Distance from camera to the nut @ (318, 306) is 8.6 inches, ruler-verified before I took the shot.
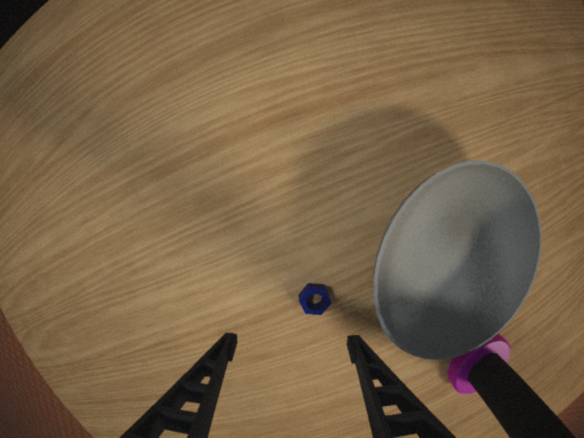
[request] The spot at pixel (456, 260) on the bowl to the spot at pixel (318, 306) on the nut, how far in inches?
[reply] About 4.9 inches.
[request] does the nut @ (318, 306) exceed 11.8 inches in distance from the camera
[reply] No.
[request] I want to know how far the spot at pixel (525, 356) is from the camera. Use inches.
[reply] About 9.8 inches.
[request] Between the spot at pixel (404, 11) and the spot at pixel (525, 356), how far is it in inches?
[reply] About 16.1 inches.
